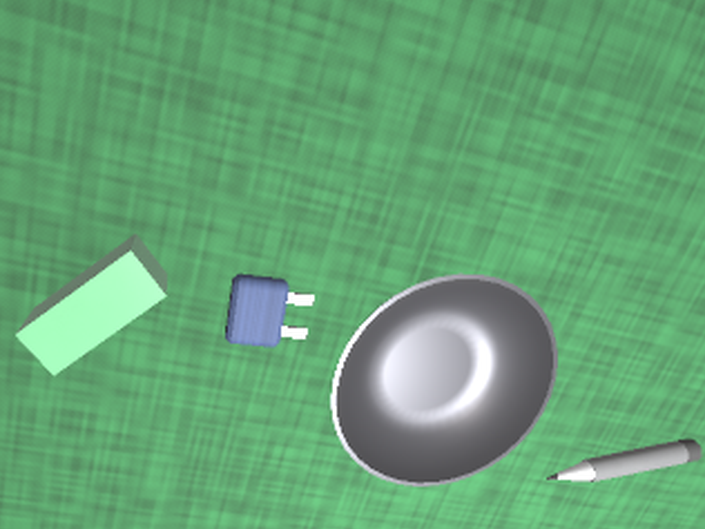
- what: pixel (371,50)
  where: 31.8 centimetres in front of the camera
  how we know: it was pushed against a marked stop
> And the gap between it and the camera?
31.8 centimetres
